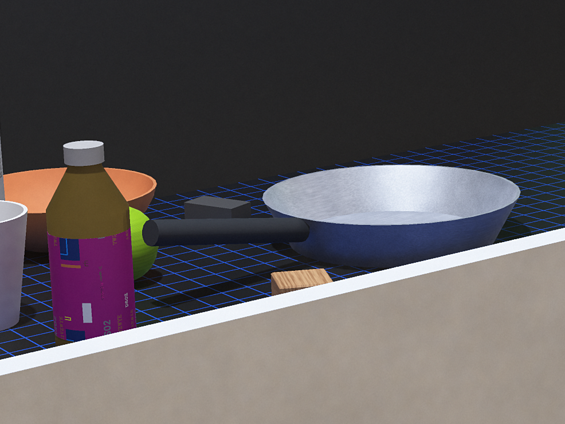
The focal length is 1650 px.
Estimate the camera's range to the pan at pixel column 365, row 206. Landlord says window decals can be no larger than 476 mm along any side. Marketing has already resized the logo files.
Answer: 1639 mm
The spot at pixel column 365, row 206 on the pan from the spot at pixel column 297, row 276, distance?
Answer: 365 mm
